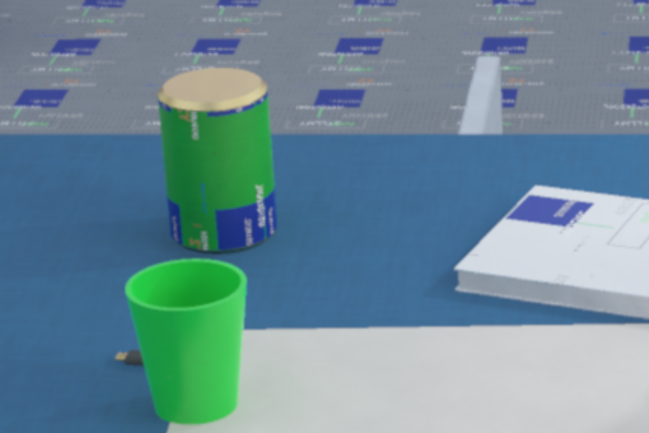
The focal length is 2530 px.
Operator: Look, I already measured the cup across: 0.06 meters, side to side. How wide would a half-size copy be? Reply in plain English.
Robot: Going by the figure you gave, it's 0.03 meters.
